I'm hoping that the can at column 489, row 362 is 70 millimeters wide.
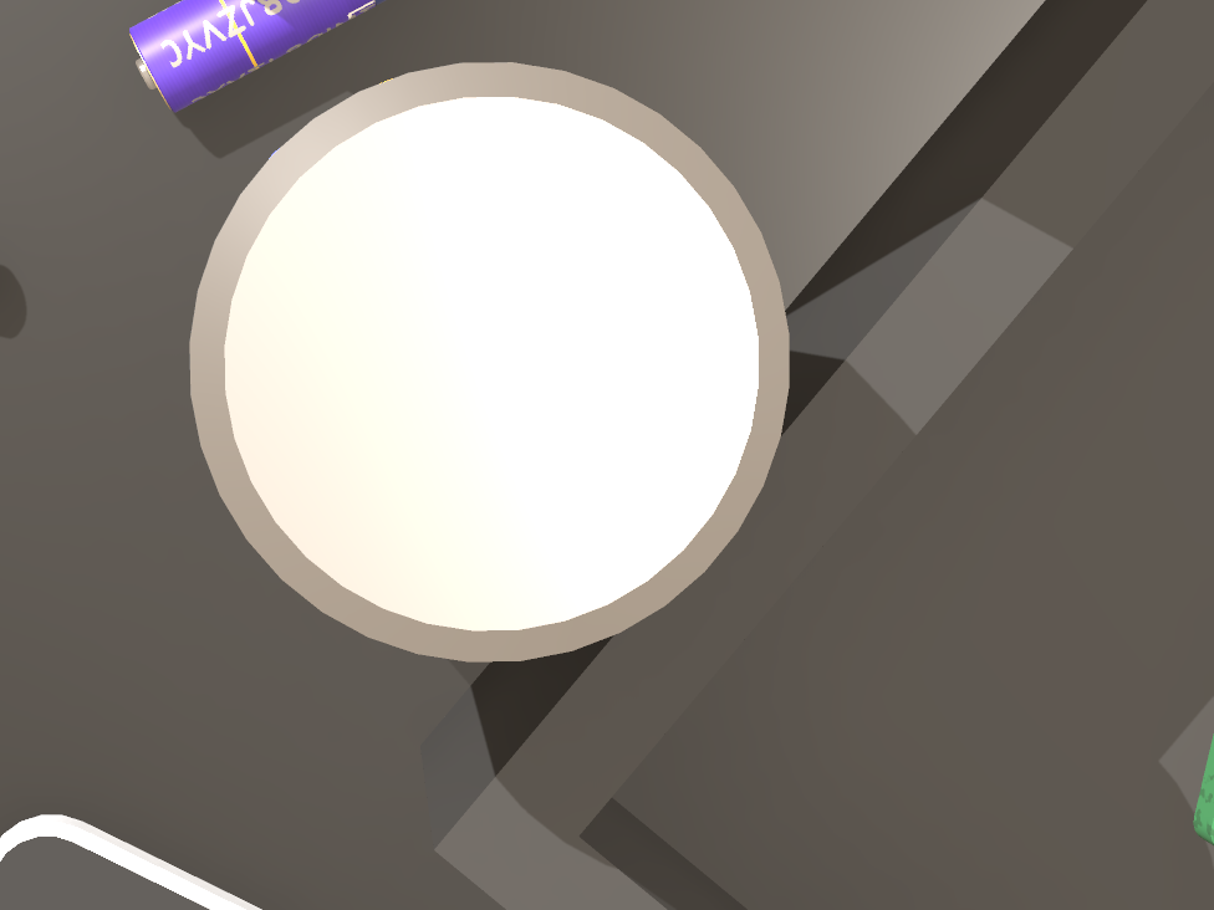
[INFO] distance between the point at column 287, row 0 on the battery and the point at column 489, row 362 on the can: 121 millimeters
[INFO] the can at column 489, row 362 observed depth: 286 millimeters
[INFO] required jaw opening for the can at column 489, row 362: 65 millimeters
